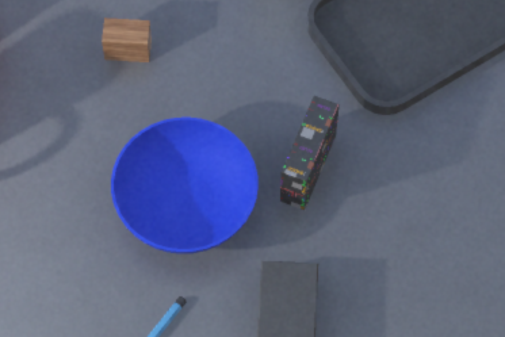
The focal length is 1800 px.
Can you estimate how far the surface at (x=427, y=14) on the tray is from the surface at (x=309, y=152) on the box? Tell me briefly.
Estimated: 0.25 metres.

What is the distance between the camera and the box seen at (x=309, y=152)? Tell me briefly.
Its depth is about 1.79 metres.

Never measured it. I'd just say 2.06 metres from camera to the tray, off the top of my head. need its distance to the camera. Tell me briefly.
The depth is 1.93 metres.

